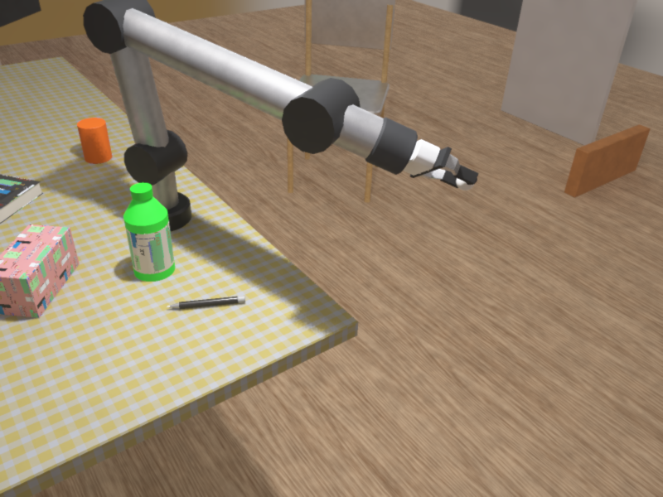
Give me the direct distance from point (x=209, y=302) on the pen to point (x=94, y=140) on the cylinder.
About 53.3 cm.
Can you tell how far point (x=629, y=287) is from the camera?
About 240.6 cm.
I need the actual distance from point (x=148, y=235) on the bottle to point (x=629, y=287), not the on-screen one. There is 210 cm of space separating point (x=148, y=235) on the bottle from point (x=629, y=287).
210 cm.
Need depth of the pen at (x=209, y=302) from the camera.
About 85.8 cm.
